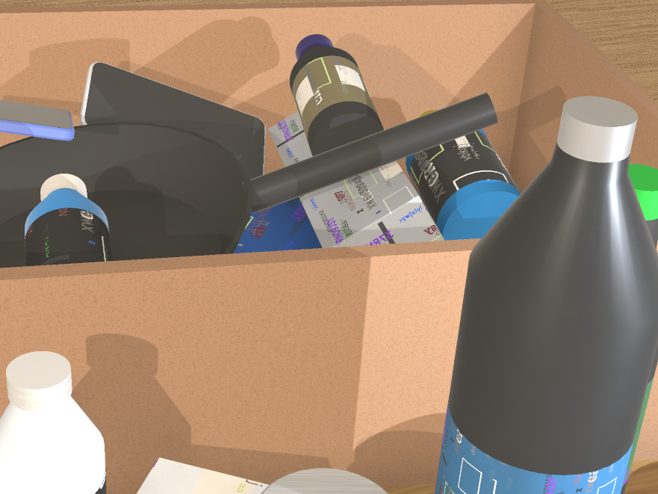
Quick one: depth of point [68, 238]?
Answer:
71.4 cm
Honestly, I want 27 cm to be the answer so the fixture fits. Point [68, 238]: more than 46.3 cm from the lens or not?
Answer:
yep
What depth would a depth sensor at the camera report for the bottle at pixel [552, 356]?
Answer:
50 cm
